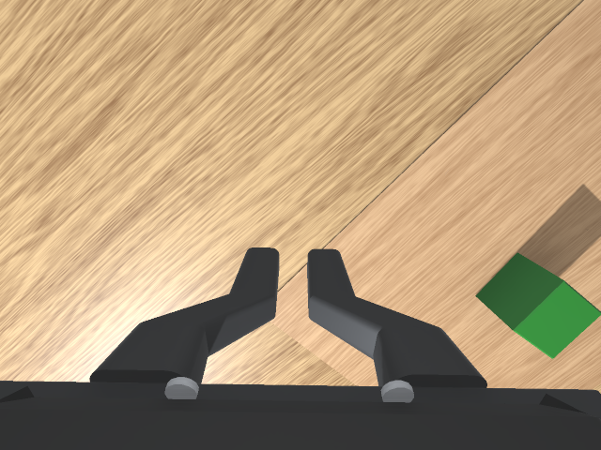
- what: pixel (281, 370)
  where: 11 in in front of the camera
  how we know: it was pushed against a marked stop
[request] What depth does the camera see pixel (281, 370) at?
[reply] 11 in.
